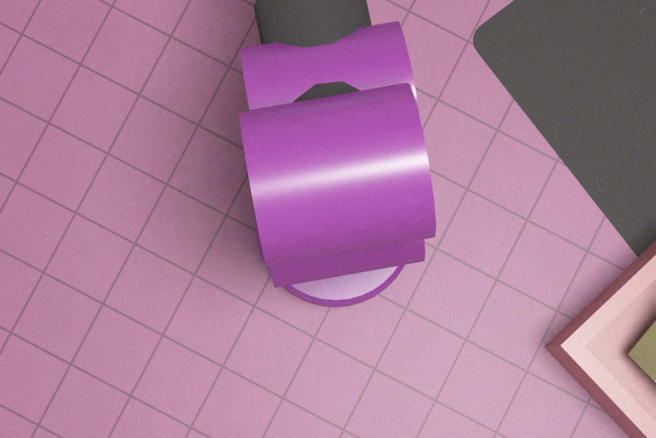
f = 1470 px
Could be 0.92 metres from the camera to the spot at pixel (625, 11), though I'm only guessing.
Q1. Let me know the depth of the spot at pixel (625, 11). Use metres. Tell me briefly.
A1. The camera sees the spot at pixel (625, 11) at a depth of 1.096 metres.

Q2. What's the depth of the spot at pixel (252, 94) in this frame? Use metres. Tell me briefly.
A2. Seen from the camera, the spot at pixel (252, 94) lies at a depth of 0.828 metres.

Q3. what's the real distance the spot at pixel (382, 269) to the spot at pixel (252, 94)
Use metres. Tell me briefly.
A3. From the spot at pixel (382, 269) to the spot at pixel (252, 94) it is 0.252 metres.

